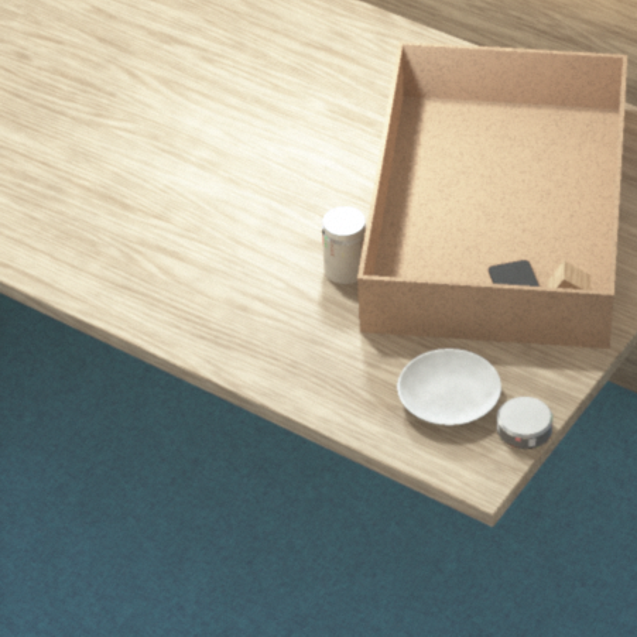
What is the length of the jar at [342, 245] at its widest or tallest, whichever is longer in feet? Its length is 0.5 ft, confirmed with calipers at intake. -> The stated value is 0.5 ft.
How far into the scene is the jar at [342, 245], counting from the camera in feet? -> That's 14.3 ft.
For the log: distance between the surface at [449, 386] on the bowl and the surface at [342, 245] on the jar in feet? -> 1.2 ft
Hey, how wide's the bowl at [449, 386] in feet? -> 0.6 ft
